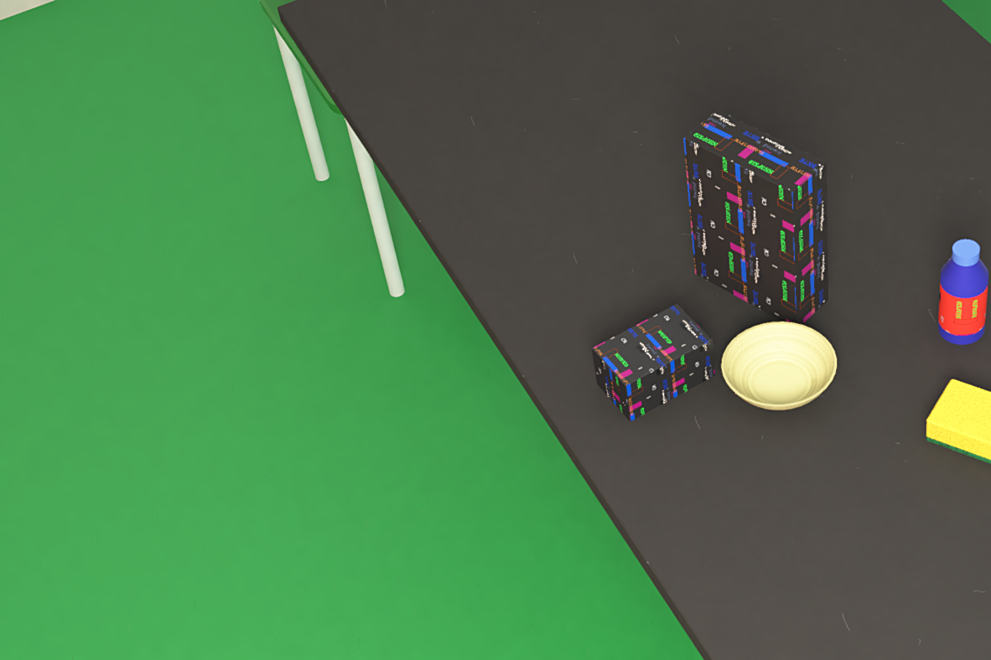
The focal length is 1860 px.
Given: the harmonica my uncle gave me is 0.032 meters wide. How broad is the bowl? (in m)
0.13 meters
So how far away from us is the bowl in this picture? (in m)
2.16 meters
